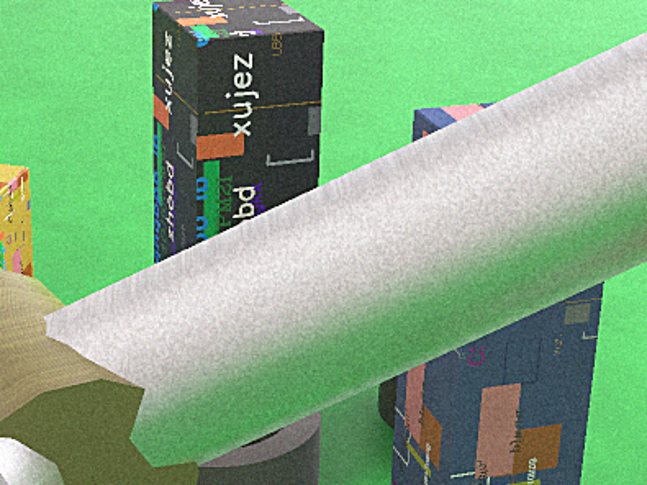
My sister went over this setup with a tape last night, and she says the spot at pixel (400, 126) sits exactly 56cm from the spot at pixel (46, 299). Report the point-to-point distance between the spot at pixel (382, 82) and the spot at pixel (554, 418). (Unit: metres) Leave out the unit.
0.559
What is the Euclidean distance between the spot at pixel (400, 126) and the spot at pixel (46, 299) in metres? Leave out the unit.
0.56
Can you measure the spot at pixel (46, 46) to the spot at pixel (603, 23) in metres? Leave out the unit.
0.428
